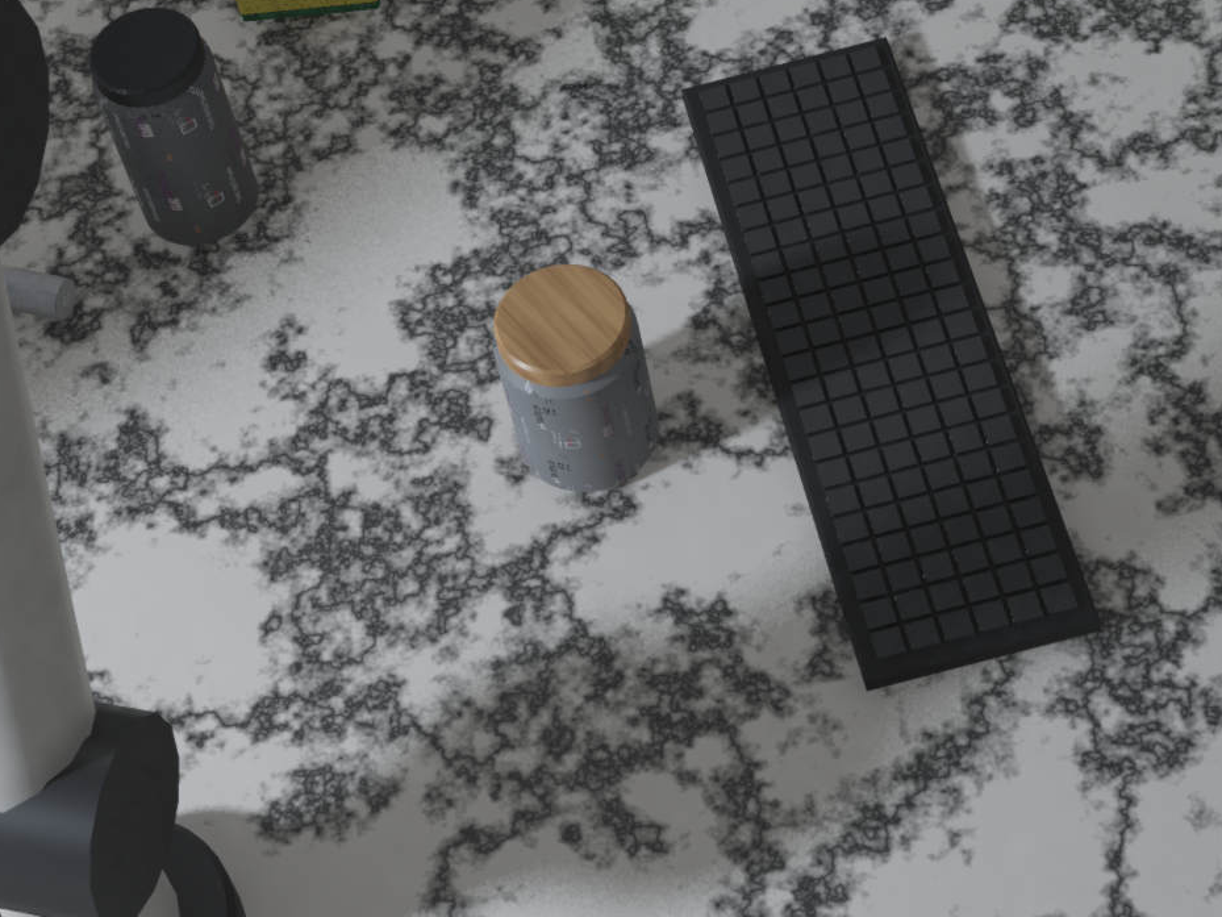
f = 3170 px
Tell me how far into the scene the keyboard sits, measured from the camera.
The z-distance from the camera to the keyboard is 180 centimetres.
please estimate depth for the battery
The battery has a depth from the camera of 190 centimetres.
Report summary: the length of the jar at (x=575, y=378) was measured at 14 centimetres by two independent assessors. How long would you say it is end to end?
The true length of the jar at (x=575, y=378), not its pixel size, is 14 centimetres.
